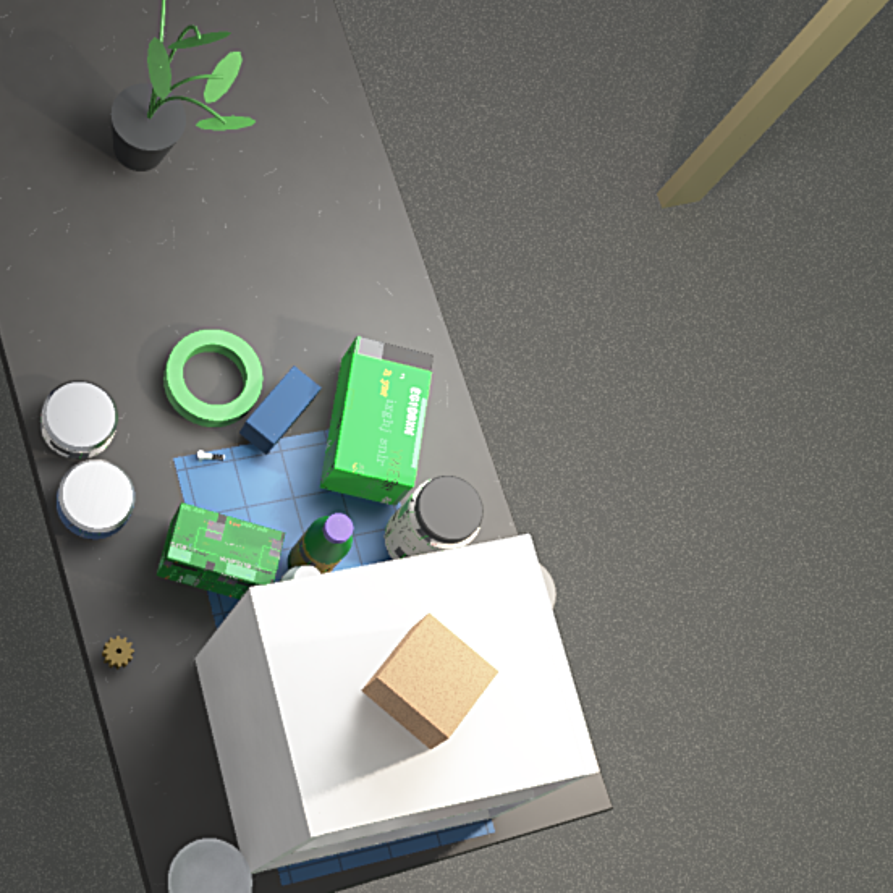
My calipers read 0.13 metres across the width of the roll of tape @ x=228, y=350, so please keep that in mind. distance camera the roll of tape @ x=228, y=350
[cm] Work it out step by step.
Physical span ≈ 13.0 cm, as given
Edges: (164, 378), (261, 378)
Apparent span = 261 - 164 = 97 px
Focal length ≈ 1890 px
Distance from the camera = focal length · physical span / apparent span = 1890 · 13.0 / 97 = 253.3 cm
